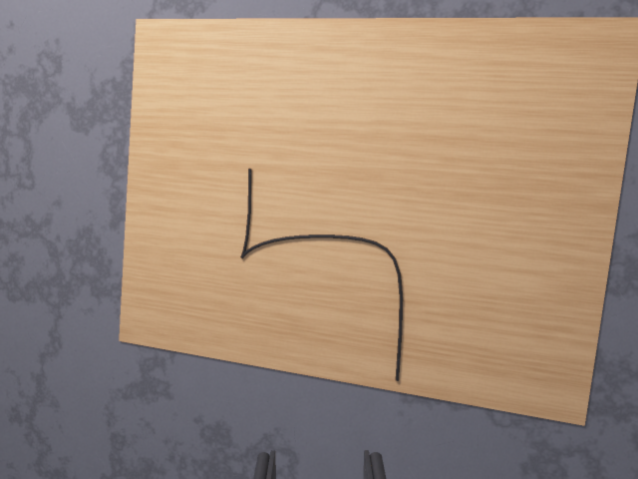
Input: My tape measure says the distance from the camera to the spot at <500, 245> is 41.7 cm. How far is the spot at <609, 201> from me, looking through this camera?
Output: 39.4 cm.
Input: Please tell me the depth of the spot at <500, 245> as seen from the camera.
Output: 41.7 cm.
